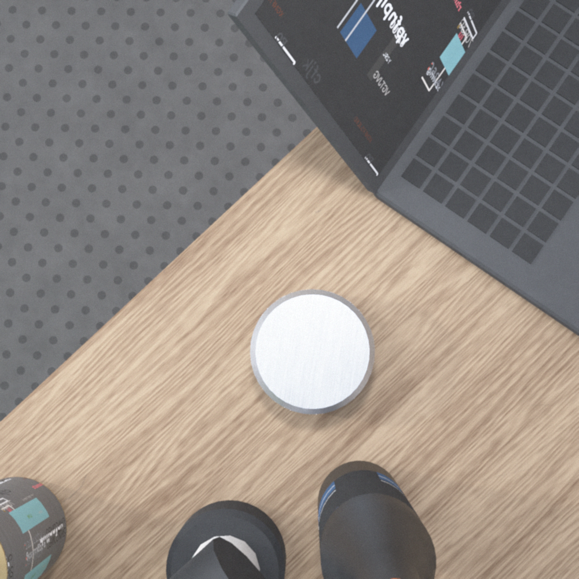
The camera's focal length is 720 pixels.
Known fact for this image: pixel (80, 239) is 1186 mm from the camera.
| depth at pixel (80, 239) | 1186 mm |
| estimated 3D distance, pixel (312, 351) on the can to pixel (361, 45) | 183 mm |
